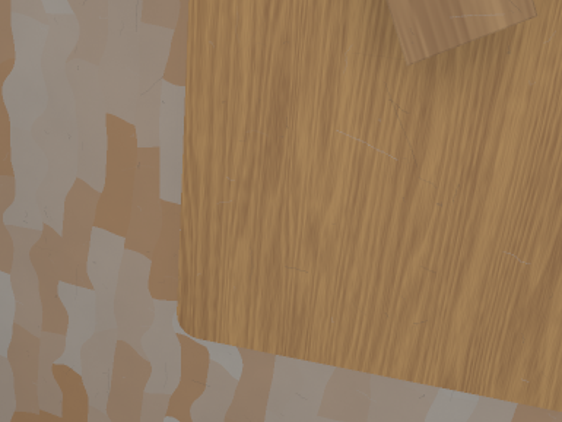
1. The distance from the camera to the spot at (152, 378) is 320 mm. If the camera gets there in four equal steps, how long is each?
80 mm
